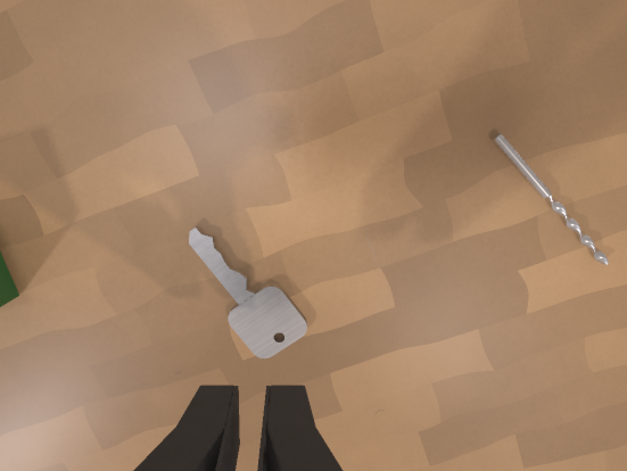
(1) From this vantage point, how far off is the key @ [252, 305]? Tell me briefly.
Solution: The camera depth at the key @ [252, 305] is 14.5 cm.
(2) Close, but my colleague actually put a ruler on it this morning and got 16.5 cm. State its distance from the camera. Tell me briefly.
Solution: The camera depth at the key @ [252, 305] is 16.5 cm.
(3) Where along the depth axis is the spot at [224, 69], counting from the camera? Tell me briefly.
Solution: The spot at [224, 69] is at a depth of 14.5 cm.
